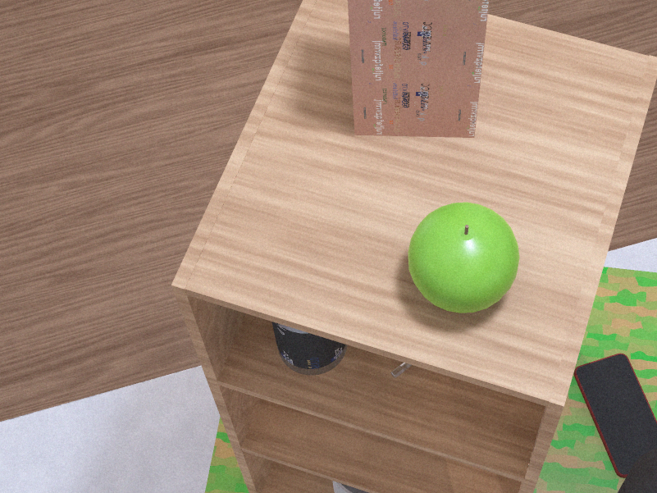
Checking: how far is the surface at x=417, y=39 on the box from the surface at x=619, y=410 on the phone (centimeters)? 73
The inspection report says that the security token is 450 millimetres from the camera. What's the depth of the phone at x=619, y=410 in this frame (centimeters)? 142.7
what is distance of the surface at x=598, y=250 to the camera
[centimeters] 90.2
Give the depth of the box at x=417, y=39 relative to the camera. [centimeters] 84.6
